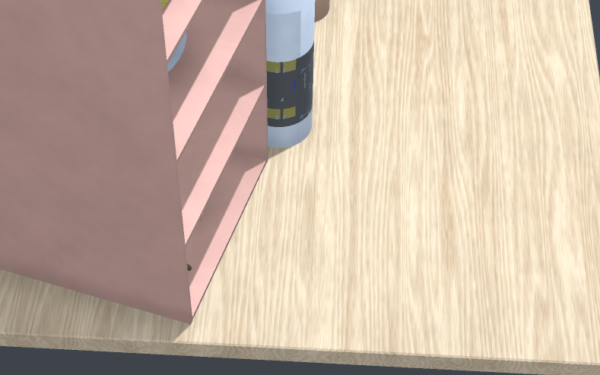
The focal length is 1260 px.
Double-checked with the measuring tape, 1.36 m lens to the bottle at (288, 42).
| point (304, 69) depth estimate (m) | 1.41 |
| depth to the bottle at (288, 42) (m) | 1.36 |
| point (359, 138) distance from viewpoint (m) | 1.49 |
